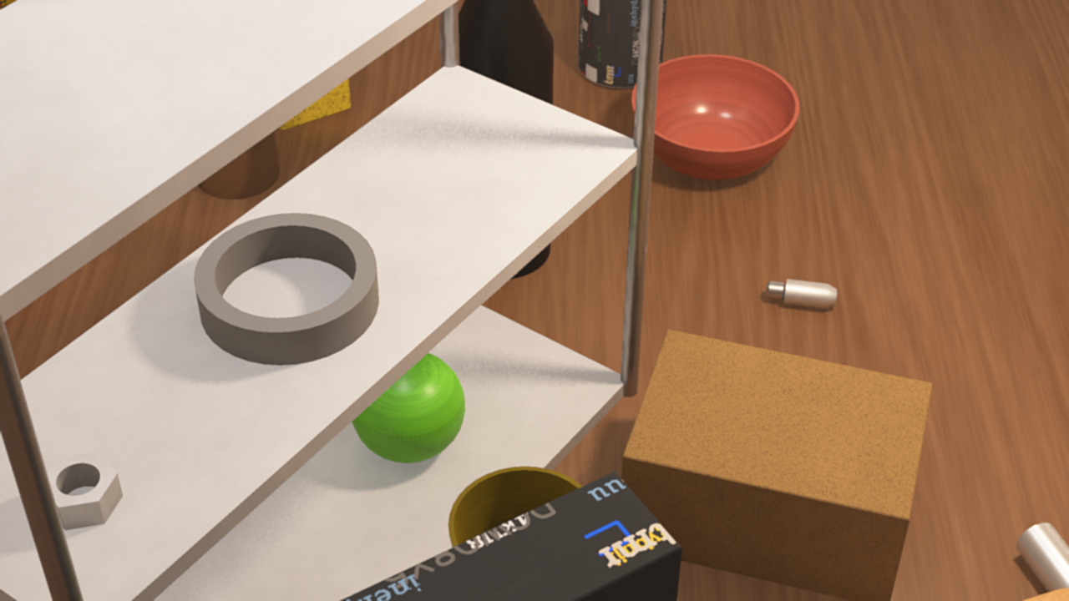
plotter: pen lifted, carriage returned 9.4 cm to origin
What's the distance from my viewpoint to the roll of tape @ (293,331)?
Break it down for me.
True size ~ 9.6 cm
Edges: (196, 296), (377, 281)
Apparent size = sqrt((377 - 196)**2 + (296 - 281)**2) = 182 px
Focal length ~ 1660 px
Depth = focal length * true size / apparent size = 1660 * 9.6 / 182 = 87.6 cm
